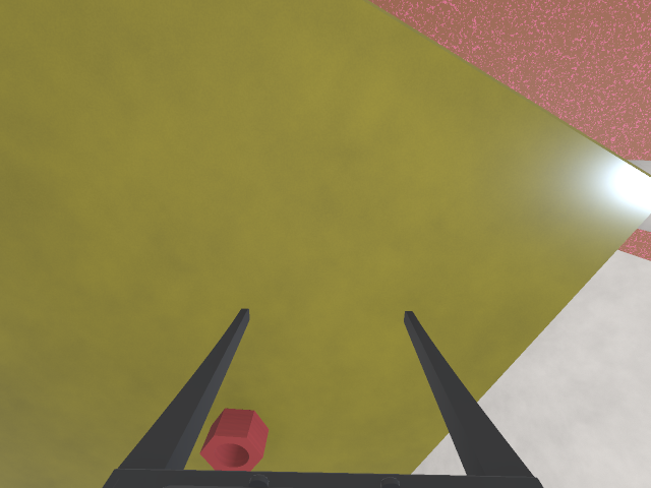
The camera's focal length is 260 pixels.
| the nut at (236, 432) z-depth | 18.2 cm. |
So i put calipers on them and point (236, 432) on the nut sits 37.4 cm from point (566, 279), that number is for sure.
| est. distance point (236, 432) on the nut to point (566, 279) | 37.4 cm. |
